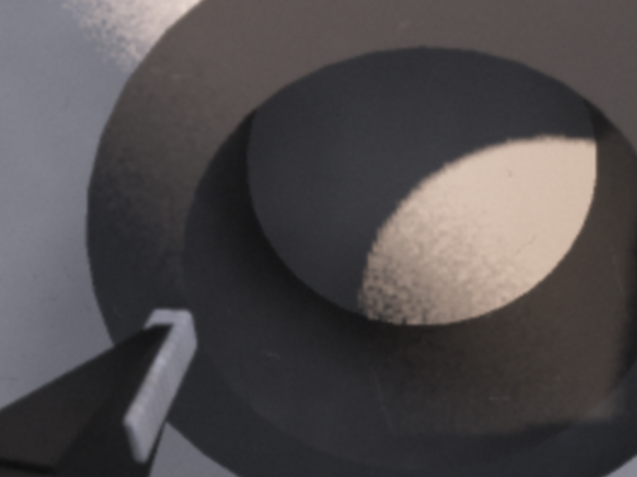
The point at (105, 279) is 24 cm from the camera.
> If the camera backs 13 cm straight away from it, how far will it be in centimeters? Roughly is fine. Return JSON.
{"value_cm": 37}
